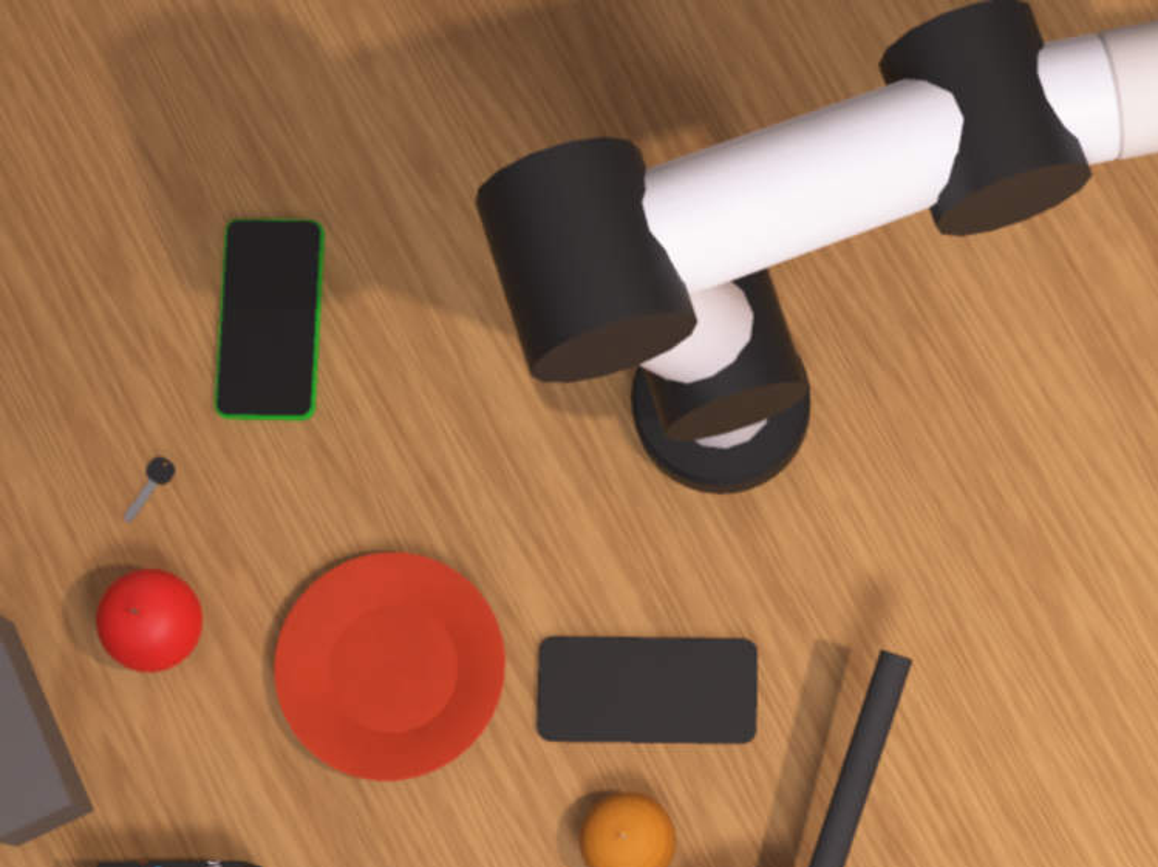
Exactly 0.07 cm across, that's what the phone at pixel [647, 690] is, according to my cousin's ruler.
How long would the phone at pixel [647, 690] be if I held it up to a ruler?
0.15m
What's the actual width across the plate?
0.16m
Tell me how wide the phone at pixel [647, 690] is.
That 0.07 cm doesn't fit this picture. I'd estimate 0.07m.
